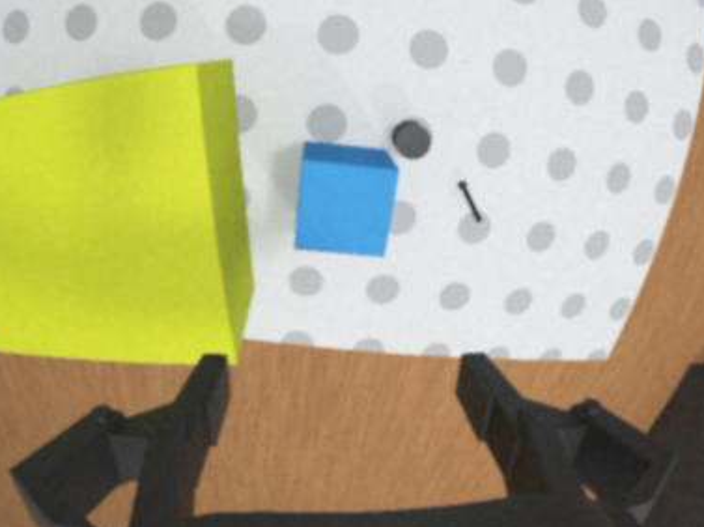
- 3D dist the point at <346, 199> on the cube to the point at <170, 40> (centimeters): 14.1
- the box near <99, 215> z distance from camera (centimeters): 18.2
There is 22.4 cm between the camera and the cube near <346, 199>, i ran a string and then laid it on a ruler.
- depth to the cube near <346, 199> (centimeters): 22.4
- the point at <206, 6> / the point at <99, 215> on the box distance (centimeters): 13.5
